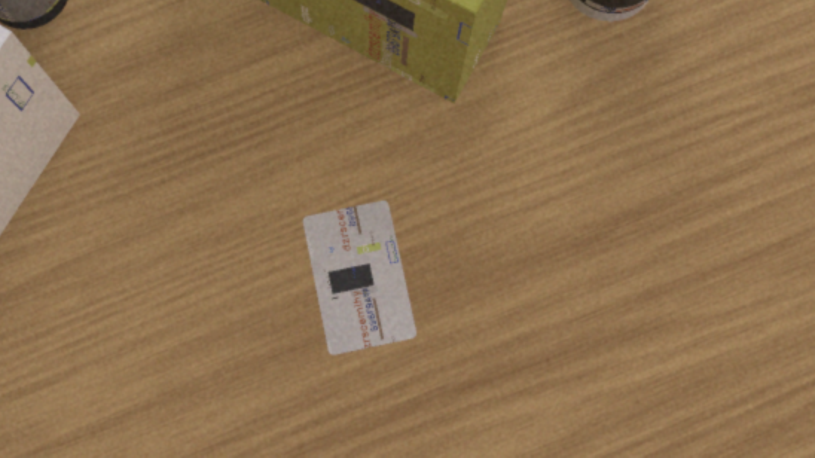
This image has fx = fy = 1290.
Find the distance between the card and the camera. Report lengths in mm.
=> 786 mm.
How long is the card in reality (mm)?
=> 85 mm.
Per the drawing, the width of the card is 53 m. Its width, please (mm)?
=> It looks closer to 53 mm, so I'd double-check that 53 m.
